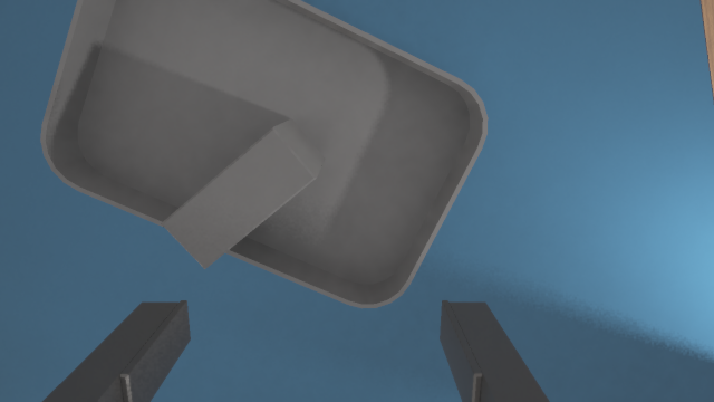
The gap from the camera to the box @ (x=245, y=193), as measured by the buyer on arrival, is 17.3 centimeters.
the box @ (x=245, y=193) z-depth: 17.3 centimeters
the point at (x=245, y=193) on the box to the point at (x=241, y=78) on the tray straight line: 6.9 centimeters
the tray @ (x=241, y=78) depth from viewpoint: 21.2 centimeters
